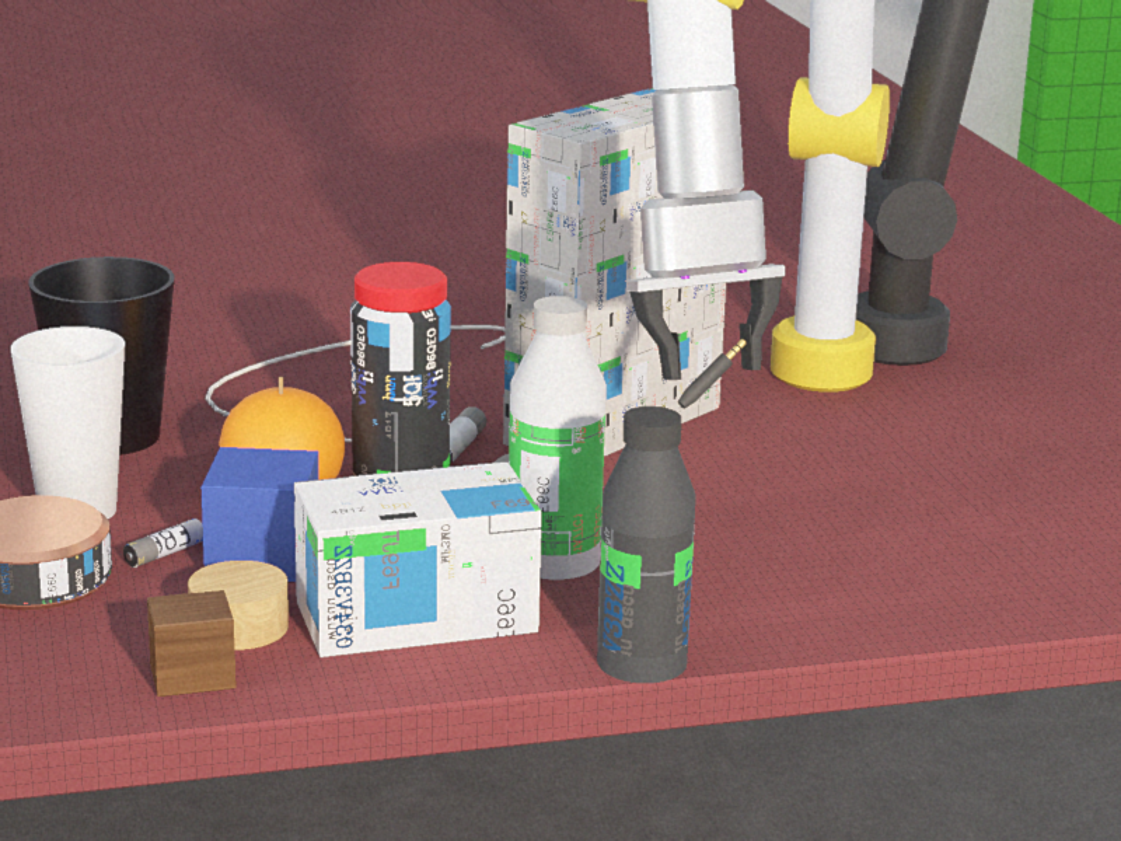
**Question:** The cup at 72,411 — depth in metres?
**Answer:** 1.33

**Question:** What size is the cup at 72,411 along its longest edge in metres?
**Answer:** 0.1

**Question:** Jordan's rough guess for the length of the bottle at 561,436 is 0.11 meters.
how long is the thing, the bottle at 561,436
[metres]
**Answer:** 0.16

